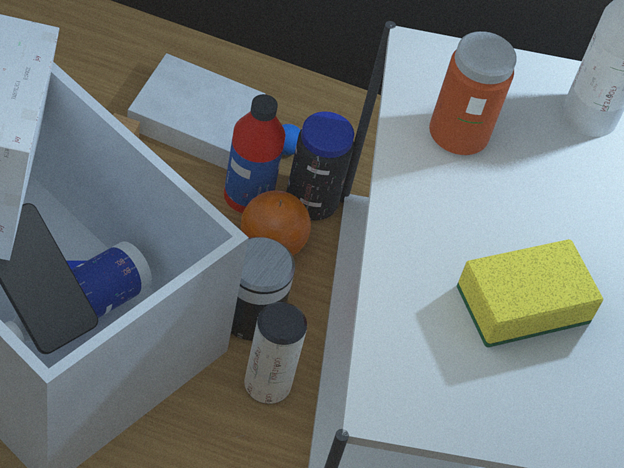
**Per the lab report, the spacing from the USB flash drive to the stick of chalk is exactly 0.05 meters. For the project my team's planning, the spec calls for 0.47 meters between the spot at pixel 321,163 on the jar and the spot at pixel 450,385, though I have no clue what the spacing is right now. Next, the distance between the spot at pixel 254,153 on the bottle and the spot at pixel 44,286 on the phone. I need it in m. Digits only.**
0.3

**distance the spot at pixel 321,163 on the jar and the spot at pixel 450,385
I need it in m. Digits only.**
0.45

